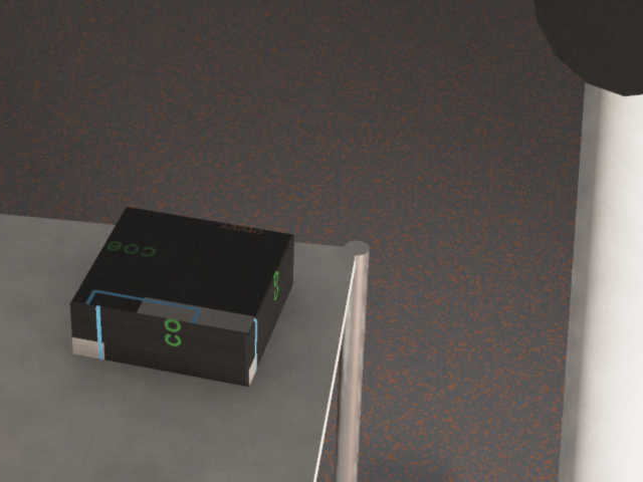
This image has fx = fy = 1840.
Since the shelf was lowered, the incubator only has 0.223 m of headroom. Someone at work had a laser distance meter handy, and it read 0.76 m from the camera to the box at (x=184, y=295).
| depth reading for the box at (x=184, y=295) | 0.76 m |
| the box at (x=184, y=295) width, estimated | 0.084 m |
